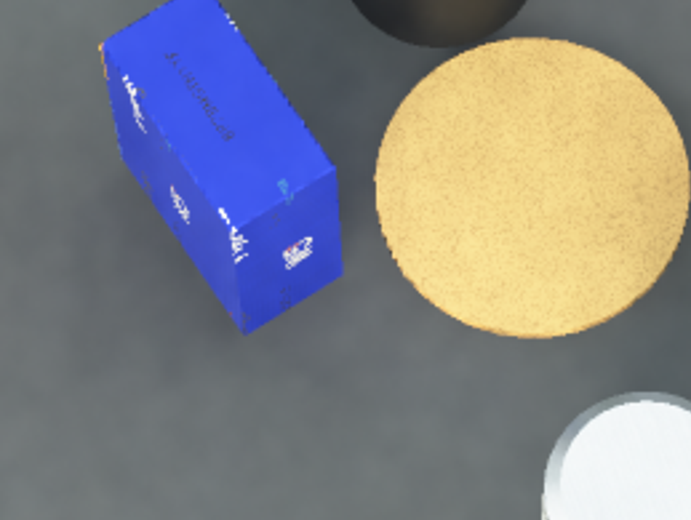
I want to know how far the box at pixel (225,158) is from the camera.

I'd estimate 1.23 meters.

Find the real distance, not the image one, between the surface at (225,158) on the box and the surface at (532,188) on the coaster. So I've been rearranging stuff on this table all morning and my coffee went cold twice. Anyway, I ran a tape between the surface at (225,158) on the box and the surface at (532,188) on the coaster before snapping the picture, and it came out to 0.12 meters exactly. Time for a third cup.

No need to estimate: it's 0.12 meters.

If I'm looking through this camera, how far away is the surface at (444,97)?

1.29 meters.

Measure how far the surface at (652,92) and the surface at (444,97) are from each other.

Straight line: 0.06 meters.

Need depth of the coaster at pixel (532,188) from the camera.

It's 1.28 meters away.

